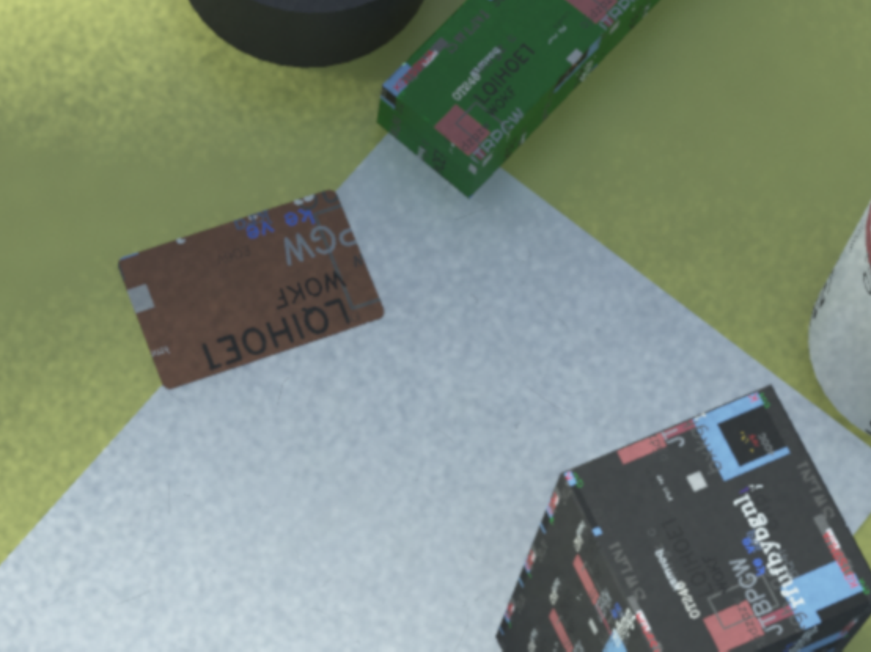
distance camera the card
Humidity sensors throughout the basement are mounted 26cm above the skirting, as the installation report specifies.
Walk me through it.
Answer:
True size ≈ 5.3 cm
Opposite edges: (228, 221), (273, 354)
Size in the image = √((273 - 228)² + (354 - 221)²) = 140 px
Focal length ≈ 3190 px
Depth = focal length × true size / size in the image = 3190 × 5.3 / 140 = 120.8 cm
